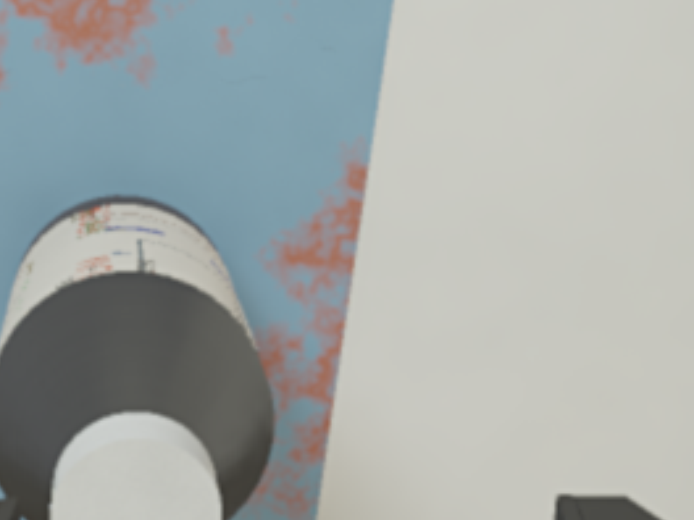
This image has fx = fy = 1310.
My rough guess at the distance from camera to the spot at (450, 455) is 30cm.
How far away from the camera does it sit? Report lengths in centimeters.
Approx. 40.1cm

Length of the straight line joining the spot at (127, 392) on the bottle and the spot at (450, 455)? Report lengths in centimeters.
Approx. 17.6cm

